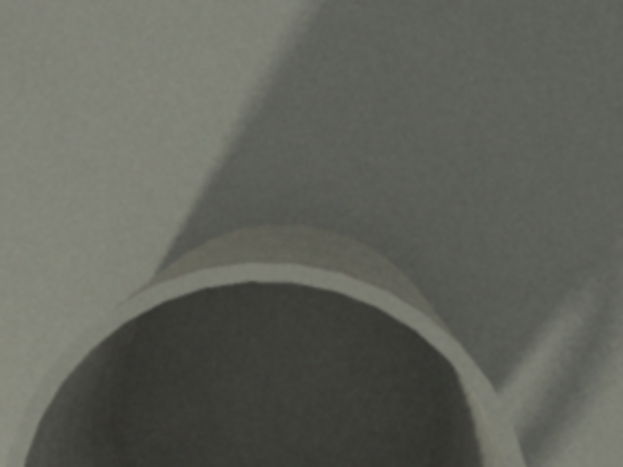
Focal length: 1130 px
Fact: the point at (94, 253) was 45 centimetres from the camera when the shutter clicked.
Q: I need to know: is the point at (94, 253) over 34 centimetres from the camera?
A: yes
